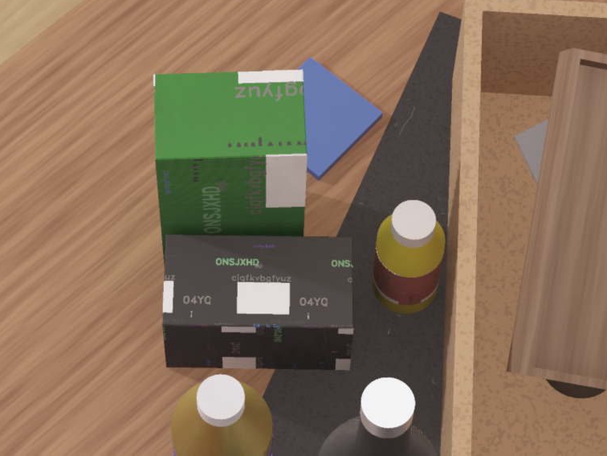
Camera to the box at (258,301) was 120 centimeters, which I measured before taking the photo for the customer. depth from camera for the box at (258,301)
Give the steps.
Distance = 120.0 cm (given)
Answer: 120.0 cm
